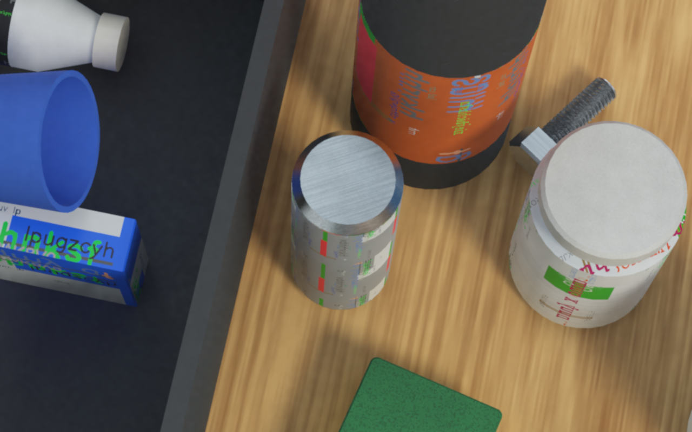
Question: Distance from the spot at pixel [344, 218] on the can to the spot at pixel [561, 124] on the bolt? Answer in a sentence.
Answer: Measured in 3D, the distance from the spot at pixel [561, 124] on the bolt to the spot at pixel [344, 218] on the can is 192 mm.

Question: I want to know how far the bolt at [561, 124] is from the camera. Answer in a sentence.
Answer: The z-distance from the camera to the bolt at [561, 124] is 1048 mm.

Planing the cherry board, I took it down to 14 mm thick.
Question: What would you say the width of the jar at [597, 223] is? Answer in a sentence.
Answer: In reality, the jar at [597, 223] is 74 mm wide.

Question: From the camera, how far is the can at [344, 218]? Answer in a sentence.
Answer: The distance between the lens and the can at [344, 218] is 905 mm.

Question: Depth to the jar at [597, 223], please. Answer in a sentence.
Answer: The distance from the camera to the jar at [597, 223] is 924 mm.

